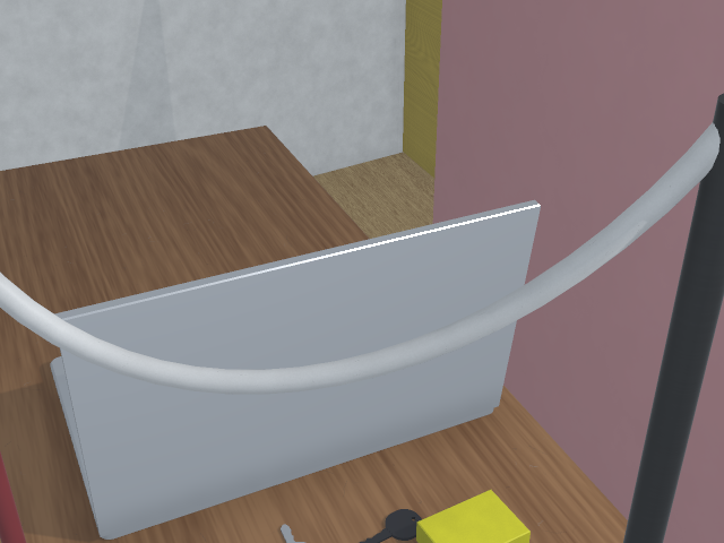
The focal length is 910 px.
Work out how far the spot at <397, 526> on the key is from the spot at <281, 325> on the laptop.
I get 0.188 m.

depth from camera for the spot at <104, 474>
Around 0.636 m.

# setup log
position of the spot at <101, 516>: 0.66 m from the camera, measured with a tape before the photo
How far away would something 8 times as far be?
It works out to 5.28 m.

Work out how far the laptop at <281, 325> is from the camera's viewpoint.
0.624 m.

